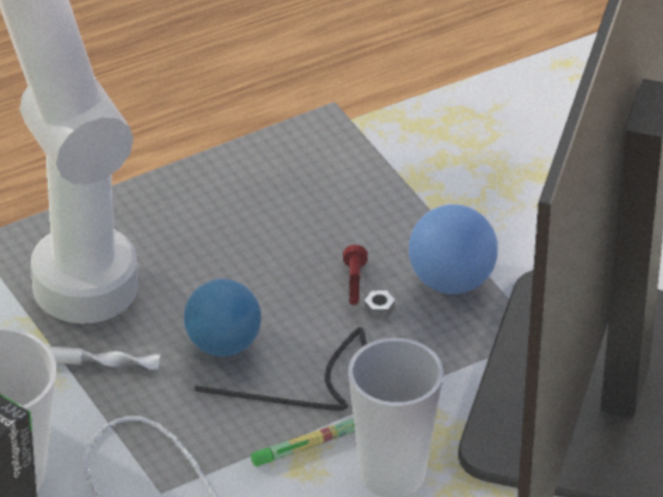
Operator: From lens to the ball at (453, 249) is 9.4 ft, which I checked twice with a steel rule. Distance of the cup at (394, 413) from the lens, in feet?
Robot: That's 8.8 ft.
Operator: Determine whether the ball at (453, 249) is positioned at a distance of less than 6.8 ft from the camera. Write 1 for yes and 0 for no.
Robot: 0
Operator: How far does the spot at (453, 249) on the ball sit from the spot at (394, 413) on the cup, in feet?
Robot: Straight line: 0.8 ft.
